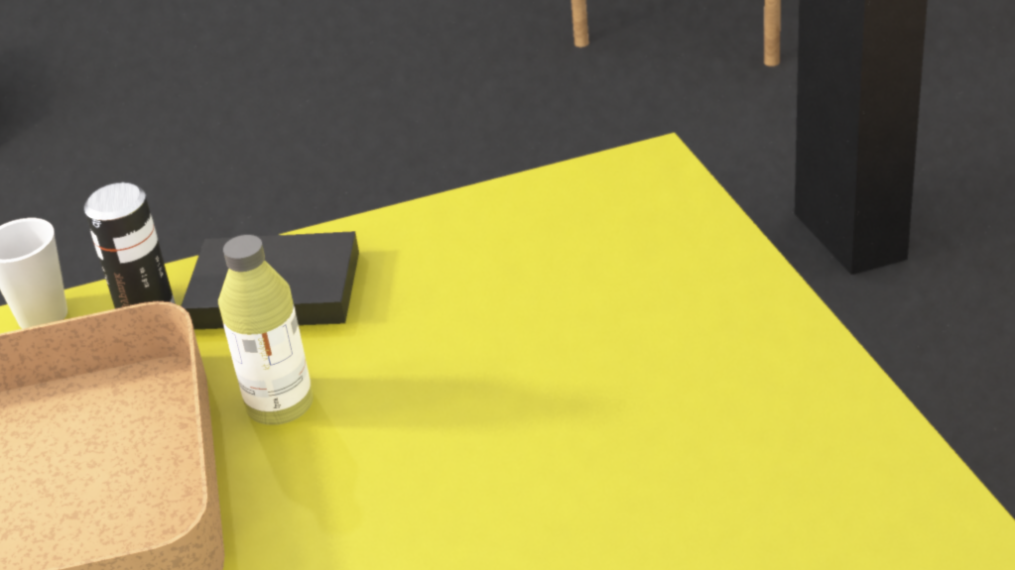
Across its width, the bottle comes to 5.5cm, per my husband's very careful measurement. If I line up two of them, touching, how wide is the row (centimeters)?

11cm

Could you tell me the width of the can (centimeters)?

5.2cm

